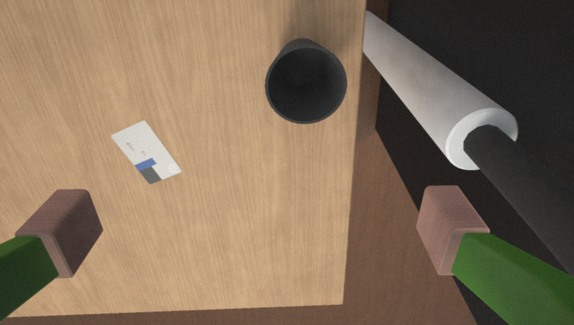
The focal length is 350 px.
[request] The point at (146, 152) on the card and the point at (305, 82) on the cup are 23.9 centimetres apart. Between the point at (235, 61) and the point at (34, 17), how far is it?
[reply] 22.5 centimetres.
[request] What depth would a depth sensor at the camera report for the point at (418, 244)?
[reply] 164.4 centimetres.
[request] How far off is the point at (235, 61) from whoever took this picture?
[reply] 41.5 centimetres.
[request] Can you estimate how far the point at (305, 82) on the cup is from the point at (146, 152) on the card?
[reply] 23.9 centimetres.
